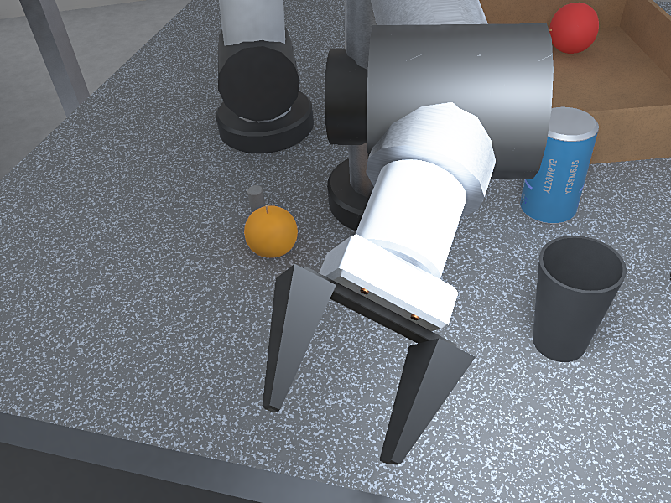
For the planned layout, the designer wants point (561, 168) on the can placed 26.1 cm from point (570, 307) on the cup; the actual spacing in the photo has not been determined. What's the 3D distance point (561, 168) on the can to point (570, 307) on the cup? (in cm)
20.6 cm
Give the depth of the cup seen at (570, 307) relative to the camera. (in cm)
52.5 cm
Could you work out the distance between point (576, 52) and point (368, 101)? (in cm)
76.7 cm
